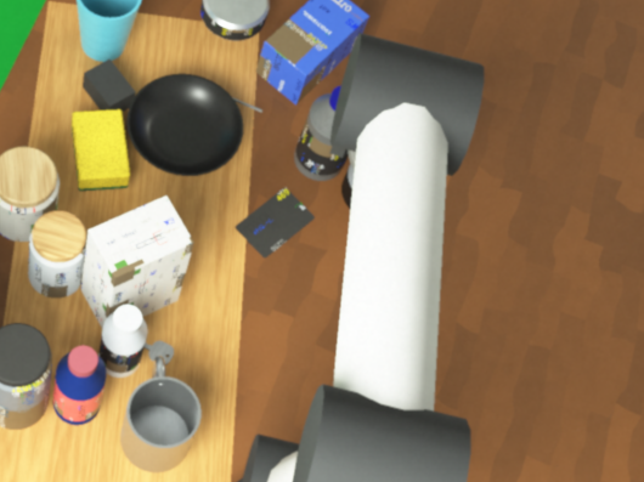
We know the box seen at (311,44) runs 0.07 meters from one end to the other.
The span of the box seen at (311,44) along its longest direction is 0.07 meters.
